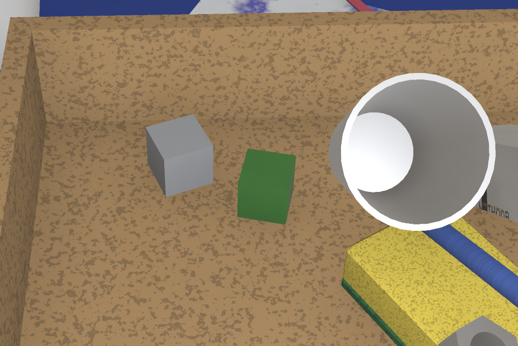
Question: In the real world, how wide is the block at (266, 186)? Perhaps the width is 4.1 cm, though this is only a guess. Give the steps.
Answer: Depth ≈ 53.7 cm
Endpoints: (238, 181), (292, 190)
Span in pixels = √((292 − 238)² + (190 − 181)²) = 55 px
Focal length ≈ 950 px
True span = depth × span in pixels ÷ focal length = 53.7 × 55 ÷ 950 = 3.1 cm
